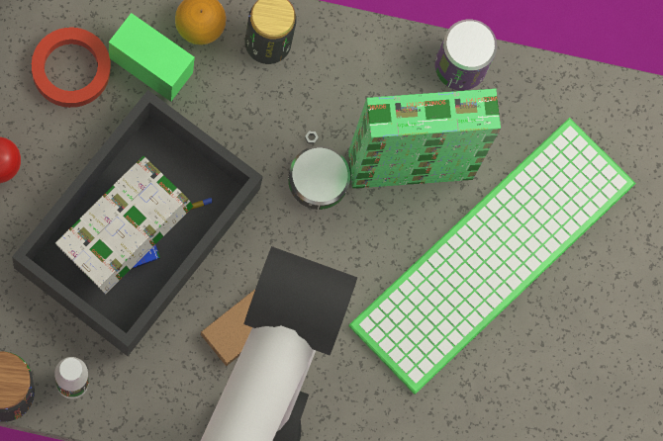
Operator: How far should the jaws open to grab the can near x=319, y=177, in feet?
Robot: About 0.3ft.
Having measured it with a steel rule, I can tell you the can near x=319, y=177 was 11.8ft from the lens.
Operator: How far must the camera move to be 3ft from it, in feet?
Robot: 8.8ft.
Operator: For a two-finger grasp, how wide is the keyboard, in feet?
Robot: About 0.4ft.
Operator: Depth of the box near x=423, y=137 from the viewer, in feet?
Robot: About 11.1ft.
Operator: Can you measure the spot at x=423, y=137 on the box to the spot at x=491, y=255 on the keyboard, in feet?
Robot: About 1ft.
